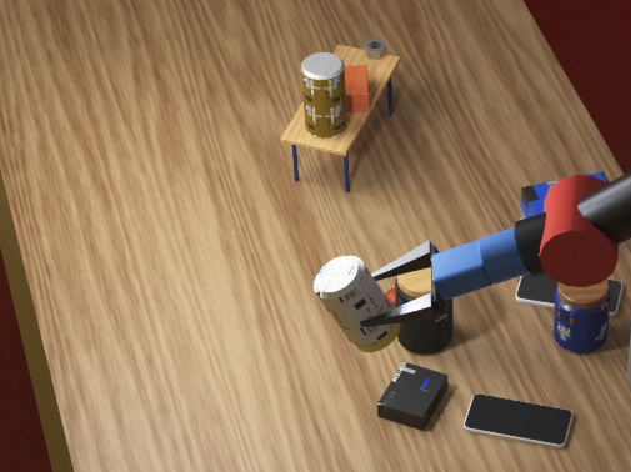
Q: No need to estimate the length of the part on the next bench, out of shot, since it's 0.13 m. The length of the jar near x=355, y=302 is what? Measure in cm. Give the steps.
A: Distance ~ 233.8 cm
Opposite edges: (328, 262), (387, 344)
Size in the image = sqrt((387 - 328)**2 + (344 - 262)**2) = 101 px
Focal length ~ 1920 px
Physical size = distance * size in the image / focal length = 233.8 * 101 / 1920 = 12.3 cm
